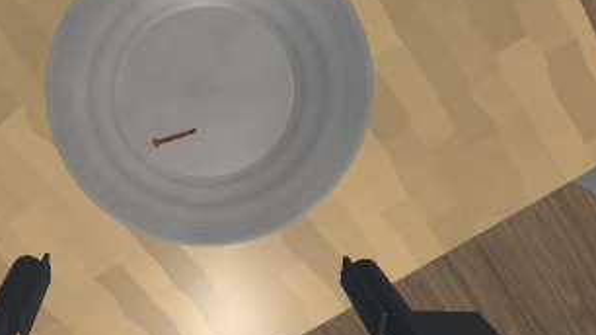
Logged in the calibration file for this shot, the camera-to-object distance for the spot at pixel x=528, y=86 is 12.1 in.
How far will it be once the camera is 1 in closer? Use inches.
11.1 in.
